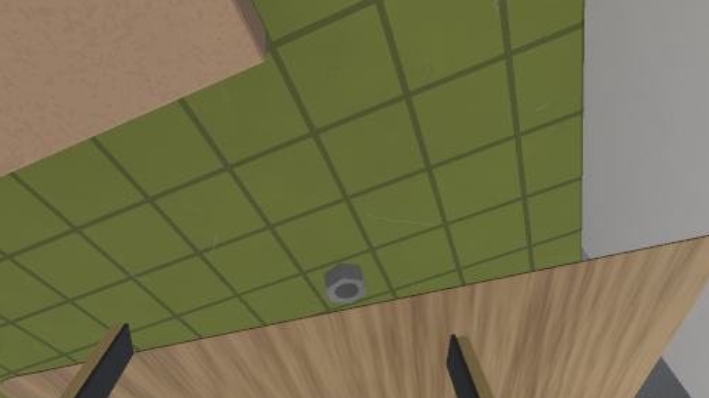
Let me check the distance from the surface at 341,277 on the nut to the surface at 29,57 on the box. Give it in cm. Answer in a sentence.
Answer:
A straight line from the surface at 341,277 on the nut to the surface at 29,57 on the box would be 15.4 cm long.
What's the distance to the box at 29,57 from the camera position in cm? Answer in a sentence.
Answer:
The camera is separated from the box at 29,57 by 11.4 cm.
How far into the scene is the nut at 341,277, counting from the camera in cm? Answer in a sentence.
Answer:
Measured from the camera, the nut at 341,277 is 22.1 cm away.
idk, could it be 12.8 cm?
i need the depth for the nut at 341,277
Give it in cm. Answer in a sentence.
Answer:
The depth at the nut at 341,277 is 22.1 cm.
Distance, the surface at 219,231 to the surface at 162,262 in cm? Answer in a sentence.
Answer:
From the surface at 219,231 to the surface at 162,262 it is 3.5 cm.
